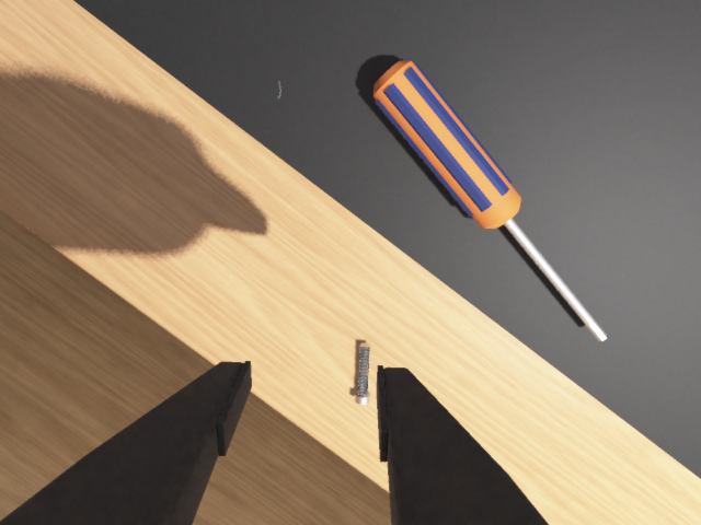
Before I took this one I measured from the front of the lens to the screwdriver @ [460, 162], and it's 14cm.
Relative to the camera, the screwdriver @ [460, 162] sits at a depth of 14cm.
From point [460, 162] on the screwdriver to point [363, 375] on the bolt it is 8.2cm.
